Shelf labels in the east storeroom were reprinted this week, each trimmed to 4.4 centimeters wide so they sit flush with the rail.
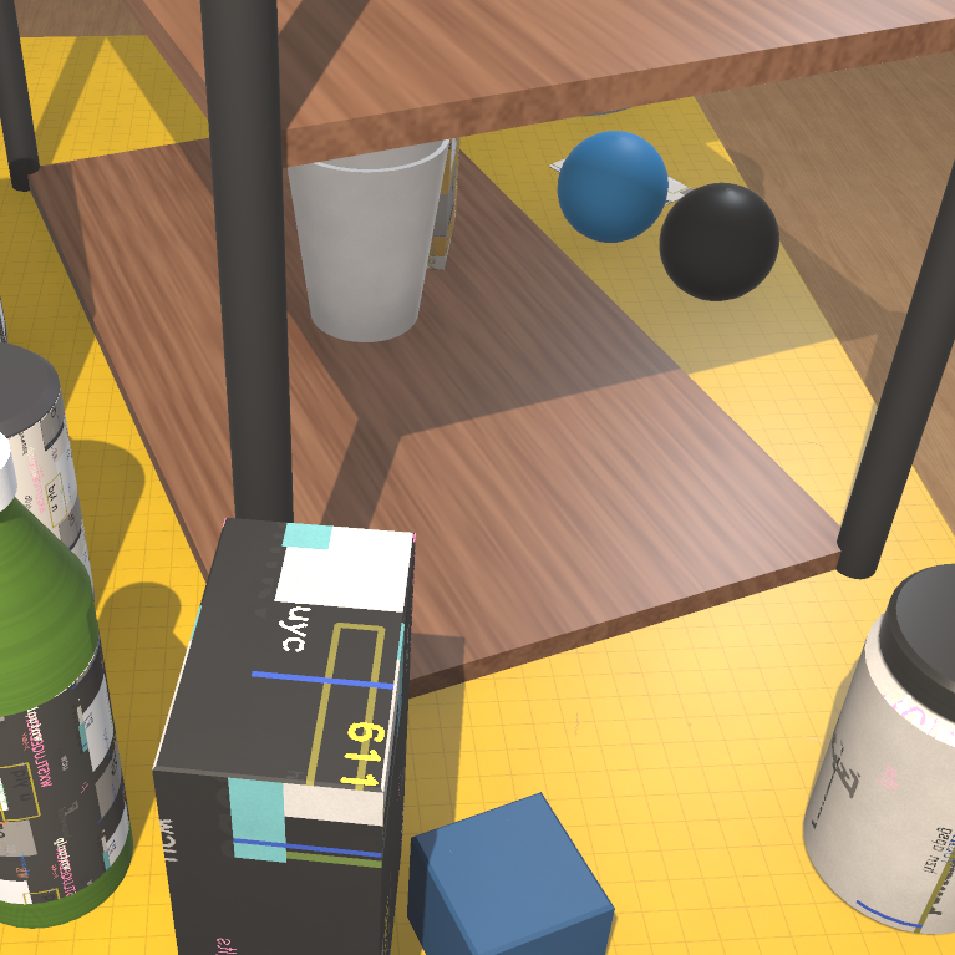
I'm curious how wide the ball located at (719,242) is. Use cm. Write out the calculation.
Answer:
Depth ≈ 76.2 cm
Endpoints: (659, 242), (778, 242)
Apparent size = 778 − 659 = 119 px
Focal length ≈ 1360 px
Real size = depth × apparent size / focal length = 76.2 × 119 / 1360 = 6.7 cm
